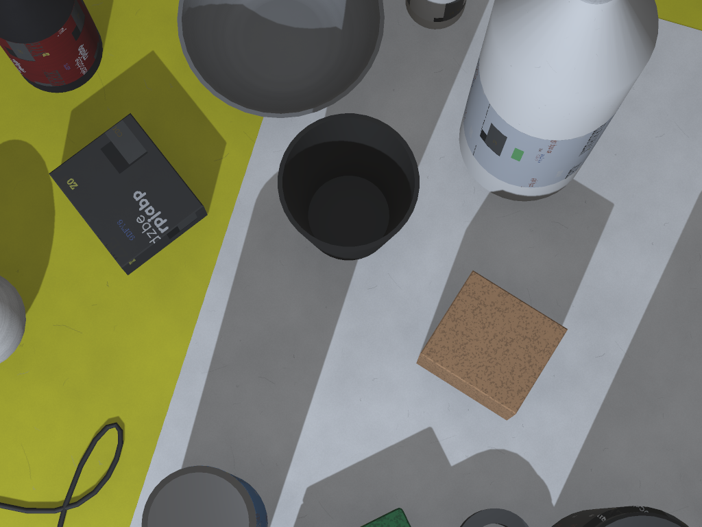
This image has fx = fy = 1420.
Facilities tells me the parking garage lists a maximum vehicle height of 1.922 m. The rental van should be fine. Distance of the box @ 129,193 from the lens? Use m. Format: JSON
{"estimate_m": 0.944}
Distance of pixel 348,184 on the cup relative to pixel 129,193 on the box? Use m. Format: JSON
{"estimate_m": 0.148}
